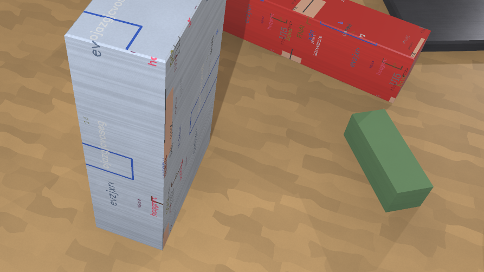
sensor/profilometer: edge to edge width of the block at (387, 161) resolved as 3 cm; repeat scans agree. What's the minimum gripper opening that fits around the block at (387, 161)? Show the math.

Real span = 3.0 cm (from the question)
So the width is 3.0 cm.
